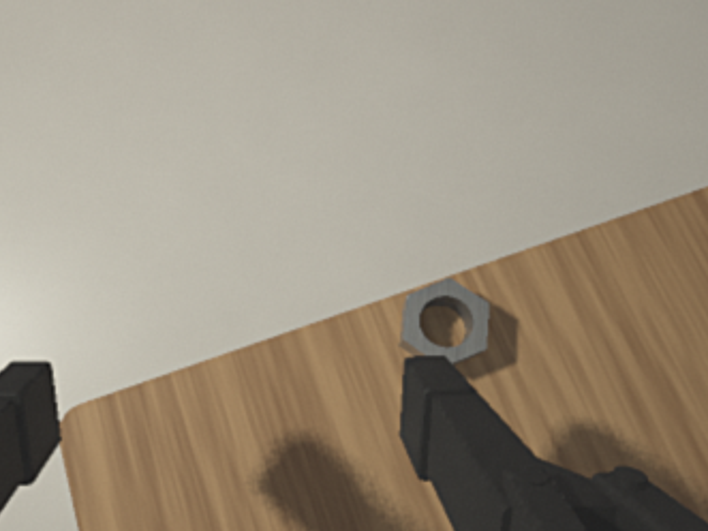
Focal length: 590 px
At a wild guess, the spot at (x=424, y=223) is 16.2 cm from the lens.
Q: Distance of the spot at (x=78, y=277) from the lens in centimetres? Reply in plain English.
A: The spot at (x=78, y=277) is at a depth of 21 cm.
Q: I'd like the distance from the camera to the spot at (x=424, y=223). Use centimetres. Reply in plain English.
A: In camera coordinates, the spot at (x=424, y=223) has a depth of 21.9 cm.
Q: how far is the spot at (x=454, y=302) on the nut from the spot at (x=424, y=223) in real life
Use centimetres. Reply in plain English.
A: The direct distance between the spot at (x=454, y=302) on the nut and the spot at (x=424, y=223) works out to 3.3 cm.
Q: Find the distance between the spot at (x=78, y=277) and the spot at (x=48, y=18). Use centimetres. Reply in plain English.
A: As the crow flies, the spot at (x=78, y=277) to the spot at (x=48, y=18) is 12 cm.
